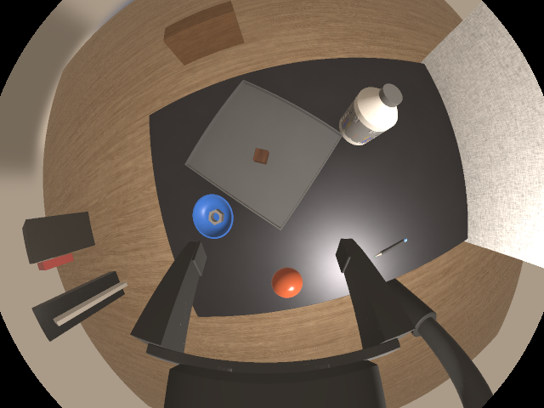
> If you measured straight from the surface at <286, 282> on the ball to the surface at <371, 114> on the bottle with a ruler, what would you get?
~28.6 centimeters
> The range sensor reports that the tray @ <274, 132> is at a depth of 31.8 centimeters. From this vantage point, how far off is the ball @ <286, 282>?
~28.1 centimeters
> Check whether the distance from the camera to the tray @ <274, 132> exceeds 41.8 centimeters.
nope
